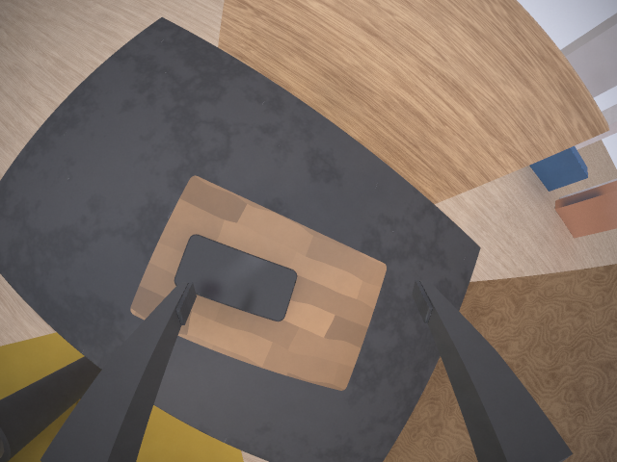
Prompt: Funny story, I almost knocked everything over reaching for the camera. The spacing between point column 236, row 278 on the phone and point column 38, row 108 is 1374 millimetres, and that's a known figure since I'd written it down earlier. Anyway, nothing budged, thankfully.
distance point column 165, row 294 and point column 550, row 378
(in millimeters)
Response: 607

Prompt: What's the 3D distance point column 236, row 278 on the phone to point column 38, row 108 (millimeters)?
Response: 1374

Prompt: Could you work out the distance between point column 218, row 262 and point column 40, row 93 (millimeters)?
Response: 1407

